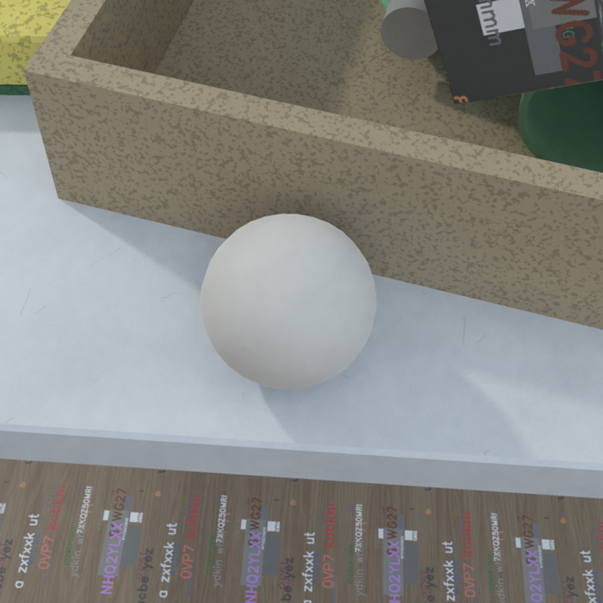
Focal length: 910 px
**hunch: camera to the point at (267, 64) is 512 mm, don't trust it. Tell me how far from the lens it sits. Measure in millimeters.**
About 469 mm

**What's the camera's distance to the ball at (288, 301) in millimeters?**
About 314 mm

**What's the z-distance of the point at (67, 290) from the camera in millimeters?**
About 387 mm

